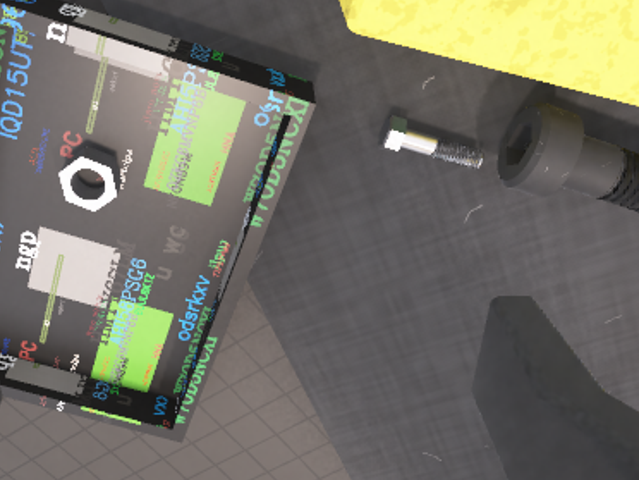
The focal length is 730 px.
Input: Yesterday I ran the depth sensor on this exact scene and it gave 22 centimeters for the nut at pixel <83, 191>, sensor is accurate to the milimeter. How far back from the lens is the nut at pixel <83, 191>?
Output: 22 centimeters
